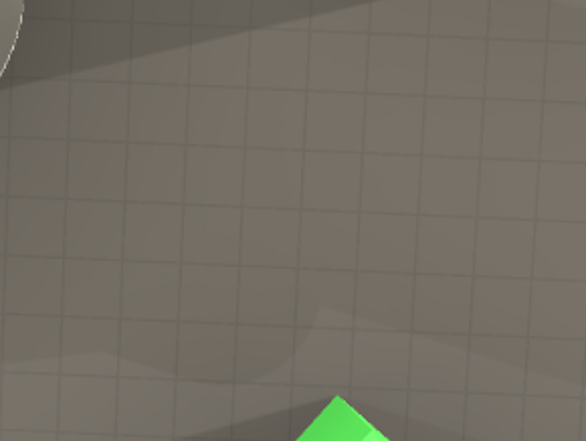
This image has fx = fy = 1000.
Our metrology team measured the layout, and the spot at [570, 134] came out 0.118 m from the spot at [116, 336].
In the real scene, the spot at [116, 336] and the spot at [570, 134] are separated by 0.118 m, point to point.
